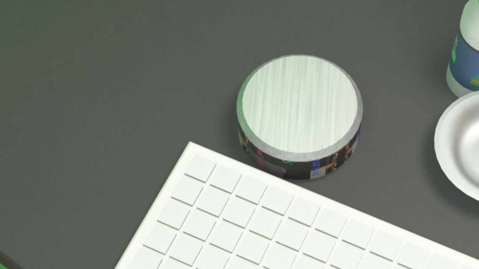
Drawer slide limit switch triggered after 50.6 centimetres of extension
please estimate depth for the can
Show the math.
True size ≈ 8.3 cm
Opposite edges: (237, 117), (361, 117)
Size in pixels = 361 − 237 = 124 px
Focal length ≈ 990 px
Depth = focal length × true size / size in pixels = 990 × 8.3 / 124 = 66.3 cm
